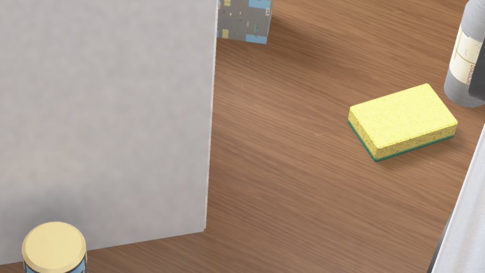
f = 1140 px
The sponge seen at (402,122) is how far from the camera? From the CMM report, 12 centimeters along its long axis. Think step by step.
Actual span = 12.0 cm (from the question)
Opposite edges: (357, 136), (446, 107)
Span in pixels = sqrt((446 - 357)^2 + (136 - 107)^2) = 94 px
Distance = focal length * actual span / span in pixels = 1140 * 12.0 / 94 = 145.5 cm
